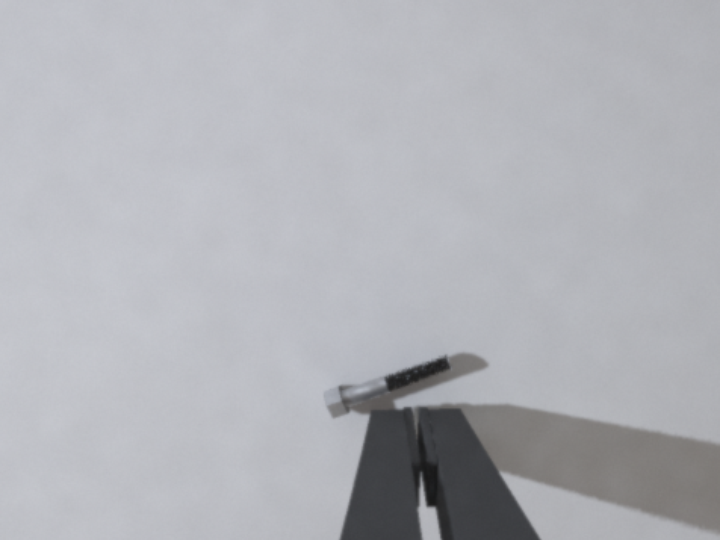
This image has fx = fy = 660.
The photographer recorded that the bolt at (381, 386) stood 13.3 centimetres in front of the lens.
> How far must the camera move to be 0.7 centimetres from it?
12.6 centimetres
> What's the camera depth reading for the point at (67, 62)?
approx. 11.2 centimetres
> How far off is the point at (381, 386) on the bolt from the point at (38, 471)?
approx. 7.8 centimetres
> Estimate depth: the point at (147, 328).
approx. 13.1 centimetres
